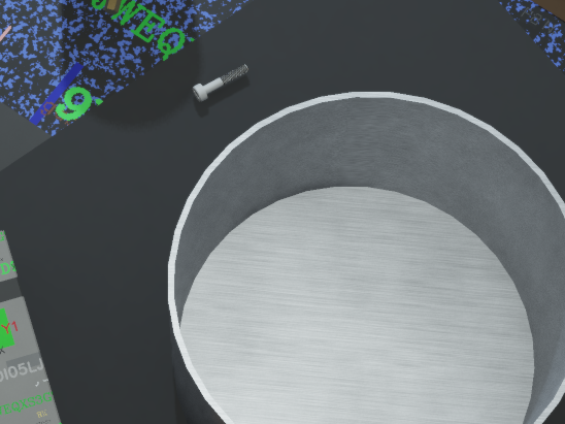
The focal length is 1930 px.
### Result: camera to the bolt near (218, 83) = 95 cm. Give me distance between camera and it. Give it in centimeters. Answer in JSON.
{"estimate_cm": 95}

